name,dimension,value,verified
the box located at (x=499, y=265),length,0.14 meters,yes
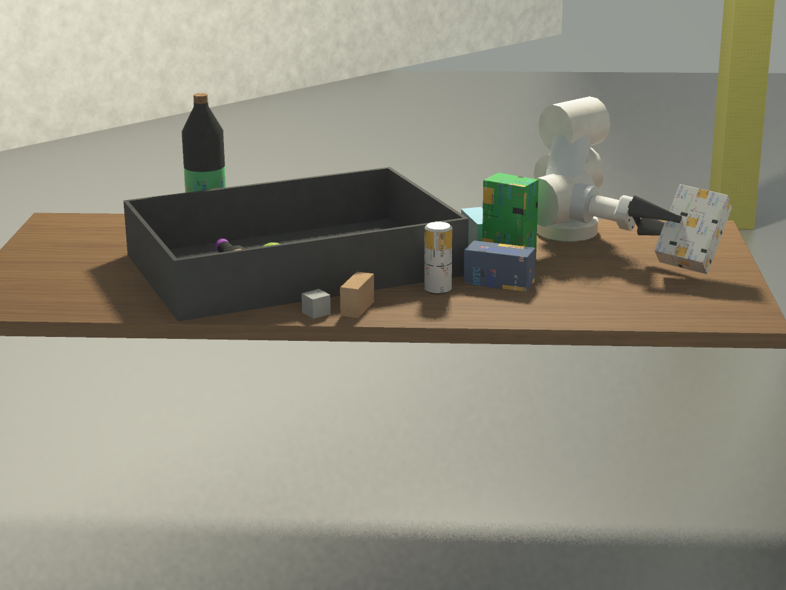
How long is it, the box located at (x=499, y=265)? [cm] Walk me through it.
Actual size = 14.0 cm (given)
Answer: 14.0 cm
